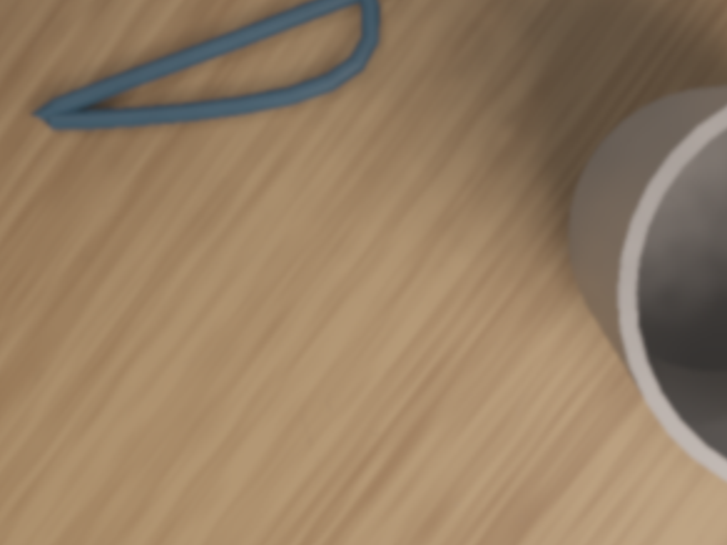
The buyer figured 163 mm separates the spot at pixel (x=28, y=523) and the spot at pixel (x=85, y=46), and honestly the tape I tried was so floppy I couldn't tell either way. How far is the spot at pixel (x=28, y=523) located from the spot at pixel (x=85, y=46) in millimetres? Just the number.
126
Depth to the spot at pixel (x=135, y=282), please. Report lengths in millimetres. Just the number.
351
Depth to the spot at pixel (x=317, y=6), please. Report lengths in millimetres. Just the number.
334
